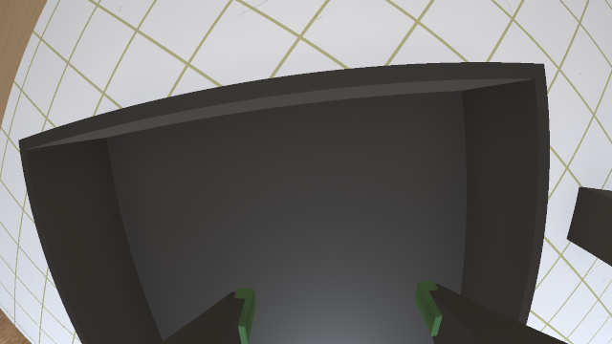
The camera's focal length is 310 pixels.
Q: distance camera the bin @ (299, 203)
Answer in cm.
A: Approximately 20cm.
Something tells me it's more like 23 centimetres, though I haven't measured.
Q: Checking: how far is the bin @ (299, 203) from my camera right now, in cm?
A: Depth: 20cm.
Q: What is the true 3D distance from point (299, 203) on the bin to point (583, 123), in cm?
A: Roughly 23.9cm.
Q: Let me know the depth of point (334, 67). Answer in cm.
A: Around 18.6cm.
